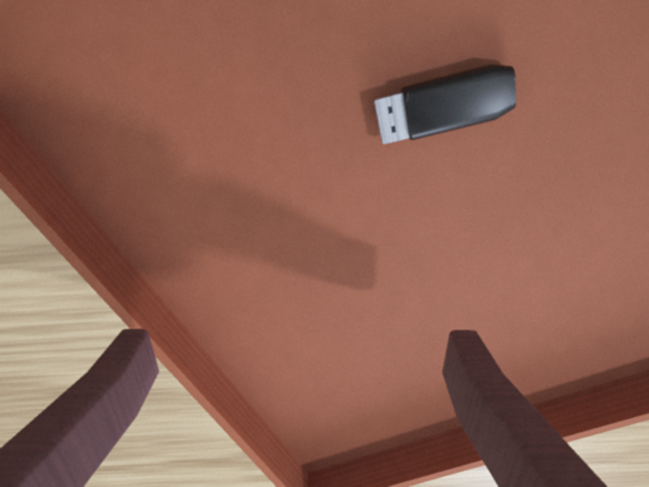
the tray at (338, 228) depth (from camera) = 15.2 centimeters
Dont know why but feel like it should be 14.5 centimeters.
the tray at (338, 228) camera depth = 15.2 centimeters
